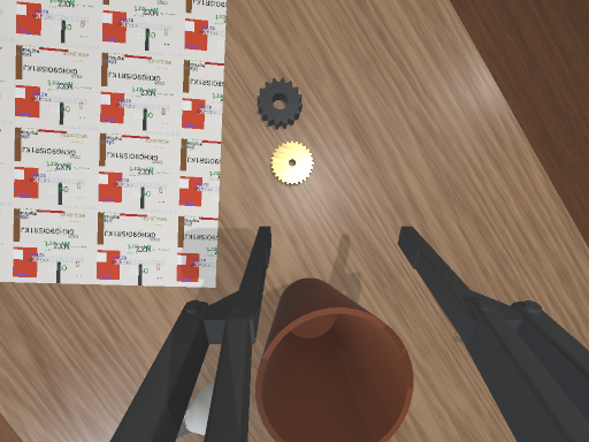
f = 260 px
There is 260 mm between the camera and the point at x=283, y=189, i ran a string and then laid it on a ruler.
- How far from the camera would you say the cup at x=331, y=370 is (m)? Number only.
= 0.216
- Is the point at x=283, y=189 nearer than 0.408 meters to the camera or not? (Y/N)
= Y
